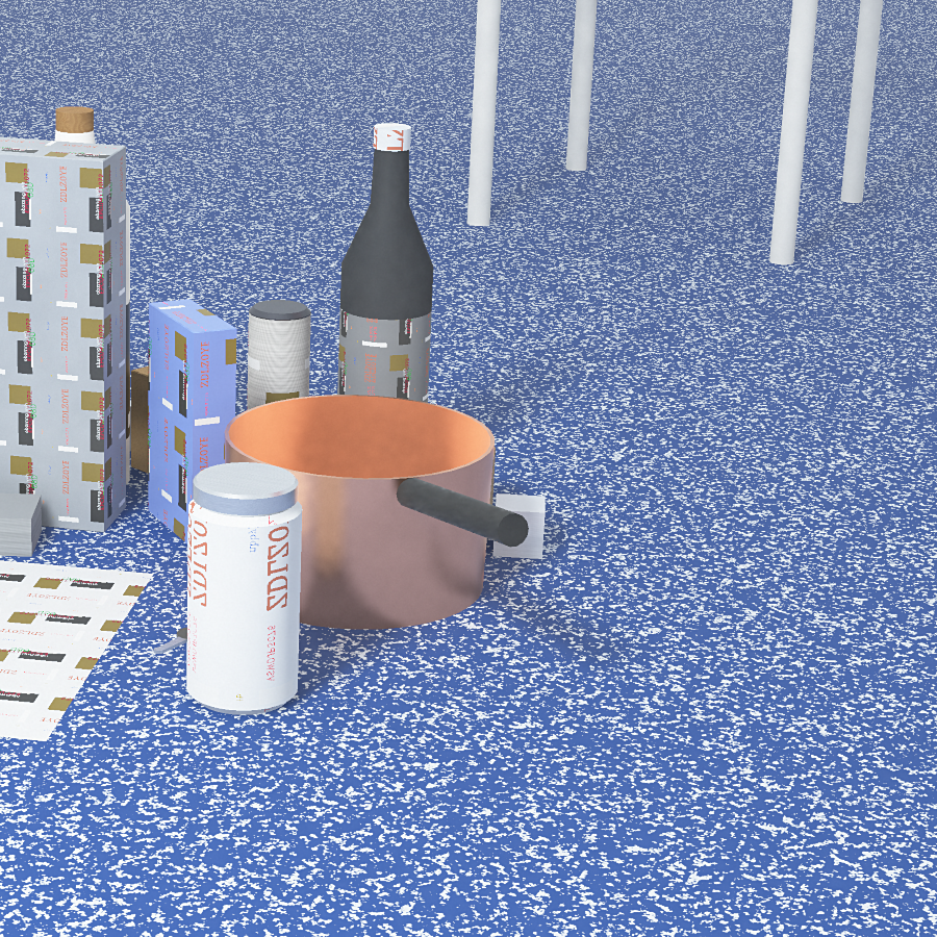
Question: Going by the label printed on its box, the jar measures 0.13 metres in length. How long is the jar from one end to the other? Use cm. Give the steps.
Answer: Physical size ≈ 13.0 cm (as stated)
There's nothing to calculate: the length is 13.0 cm.
